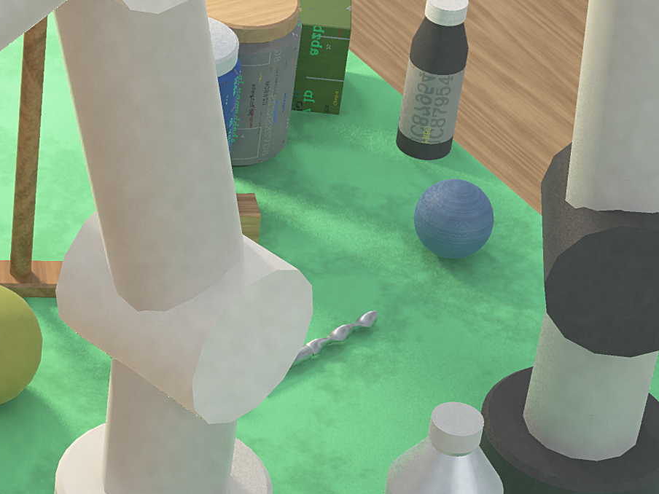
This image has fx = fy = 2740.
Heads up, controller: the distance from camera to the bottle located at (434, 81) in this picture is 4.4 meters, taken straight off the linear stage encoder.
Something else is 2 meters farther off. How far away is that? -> 6.4 meters.
